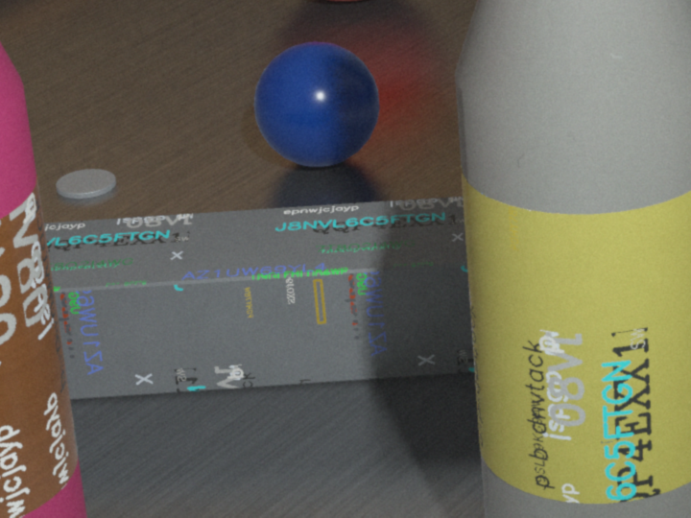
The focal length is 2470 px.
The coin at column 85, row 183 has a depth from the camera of 84 cm.
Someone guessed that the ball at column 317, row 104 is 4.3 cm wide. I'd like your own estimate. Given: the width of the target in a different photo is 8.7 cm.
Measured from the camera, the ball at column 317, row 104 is 82.5 cm away.
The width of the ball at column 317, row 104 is 4.2 cm.
